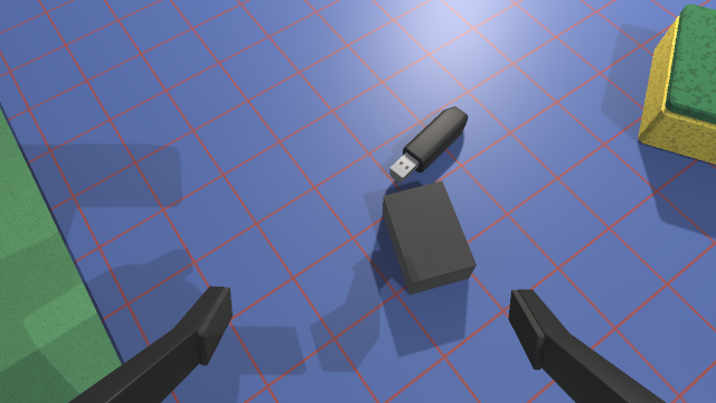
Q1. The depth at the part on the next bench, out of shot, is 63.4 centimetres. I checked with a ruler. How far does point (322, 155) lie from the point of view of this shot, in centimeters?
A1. 24.9

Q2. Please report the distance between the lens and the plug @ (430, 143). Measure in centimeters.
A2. 23.5

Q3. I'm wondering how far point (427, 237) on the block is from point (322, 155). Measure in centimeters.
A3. 7.3

